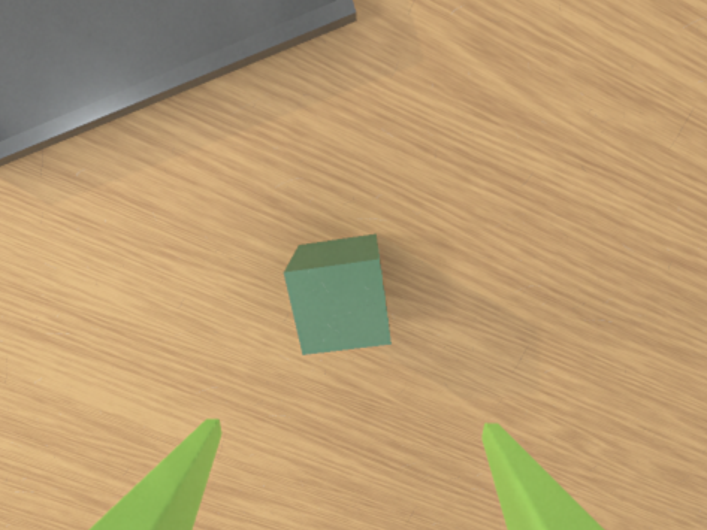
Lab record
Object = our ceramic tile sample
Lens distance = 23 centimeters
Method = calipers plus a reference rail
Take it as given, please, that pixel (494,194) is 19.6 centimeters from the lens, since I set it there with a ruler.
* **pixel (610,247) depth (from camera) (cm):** 20.3
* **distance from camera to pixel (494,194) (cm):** 19.6
